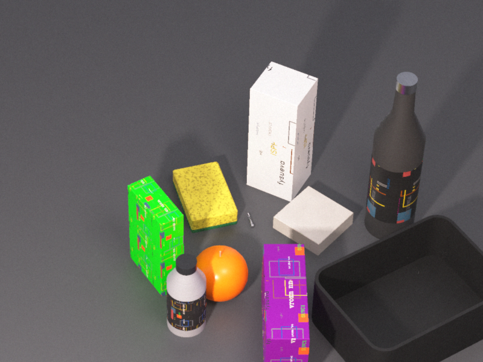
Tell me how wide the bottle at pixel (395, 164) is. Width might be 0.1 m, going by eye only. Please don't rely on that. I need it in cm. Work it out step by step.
Distance ~ 246.0 cm
Opposite edges: (371, 153), (422, 158)
Size in the image = sqrt((422 - 371)**2 + (158 - 153)**2) = 51 px
Focal length ~ 1680 px
True size = distance * size in the image / focal length = 246.0 * 51 / 1680 = 7.5 cm
